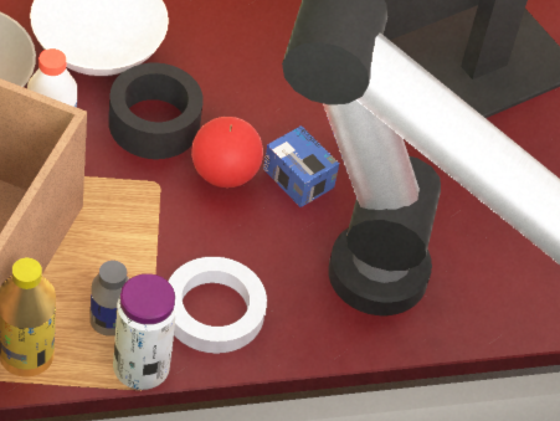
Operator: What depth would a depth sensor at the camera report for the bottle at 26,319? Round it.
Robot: 6 feet
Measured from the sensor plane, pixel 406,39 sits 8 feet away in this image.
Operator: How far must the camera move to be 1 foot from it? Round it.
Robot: 7 feet
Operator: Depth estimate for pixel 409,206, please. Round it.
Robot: 7 feet
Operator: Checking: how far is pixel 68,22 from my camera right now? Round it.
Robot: 8 feet
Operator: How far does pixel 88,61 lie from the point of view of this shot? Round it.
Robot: 8 feet
